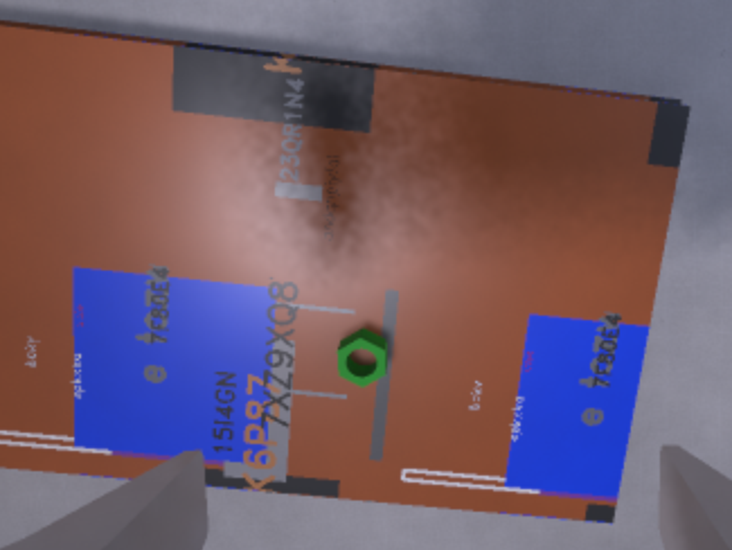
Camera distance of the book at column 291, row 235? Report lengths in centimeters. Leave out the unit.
23.3

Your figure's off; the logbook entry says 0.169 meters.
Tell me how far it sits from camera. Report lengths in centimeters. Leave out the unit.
16.9

